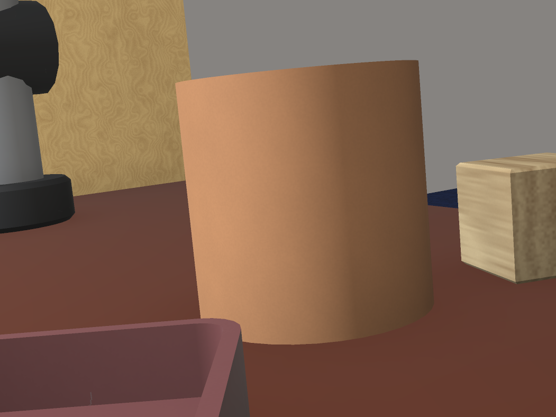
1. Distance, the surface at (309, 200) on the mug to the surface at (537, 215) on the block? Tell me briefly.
10.5 cm or so.
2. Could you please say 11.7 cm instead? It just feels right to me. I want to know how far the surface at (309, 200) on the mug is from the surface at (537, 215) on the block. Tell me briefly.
~10.5 cm
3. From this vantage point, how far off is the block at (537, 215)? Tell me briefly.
Depth: 29.5 cm.
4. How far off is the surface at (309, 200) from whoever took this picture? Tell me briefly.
24.3 cm from the camera.
